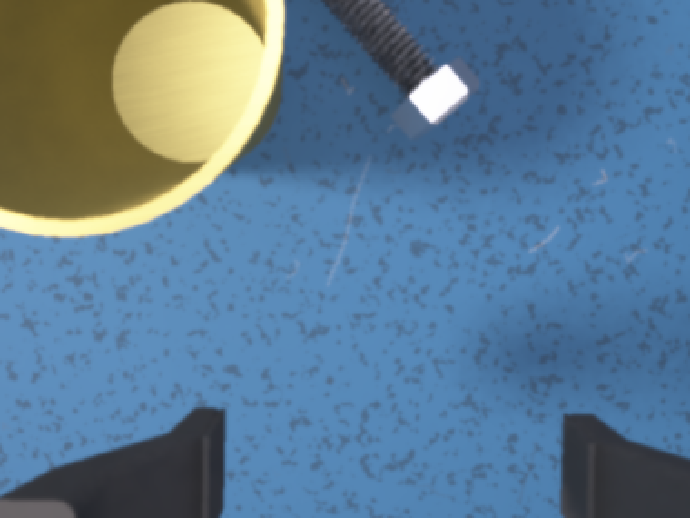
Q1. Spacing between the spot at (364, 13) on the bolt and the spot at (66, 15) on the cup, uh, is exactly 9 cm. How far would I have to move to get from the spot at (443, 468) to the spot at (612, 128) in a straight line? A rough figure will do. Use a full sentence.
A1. As the crow flies, the spot at (443, 468) to the spot at (612, 128) is 13 cm.

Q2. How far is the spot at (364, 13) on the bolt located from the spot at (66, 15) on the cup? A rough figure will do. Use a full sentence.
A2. Going straight from the spot at (364, 13) on the bolt to the spot at (66, 15) on the cup covers 9 cm.

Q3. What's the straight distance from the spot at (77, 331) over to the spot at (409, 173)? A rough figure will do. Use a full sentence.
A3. The 3D distance between the spot at (77, 331) and the spot at (409, 173) comes to 13 cm.

